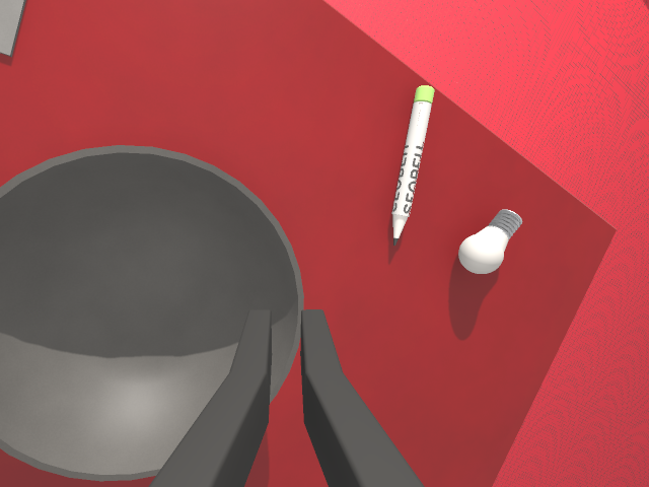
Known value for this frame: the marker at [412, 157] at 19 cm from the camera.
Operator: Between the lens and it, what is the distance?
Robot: 19 cm
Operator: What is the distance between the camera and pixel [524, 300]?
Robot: about 24.2 cm
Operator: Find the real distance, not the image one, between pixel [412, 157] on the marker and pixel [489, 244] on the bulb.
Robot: about 6.1 cm
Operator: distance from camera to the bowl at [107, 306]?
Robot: about 14.9 cm
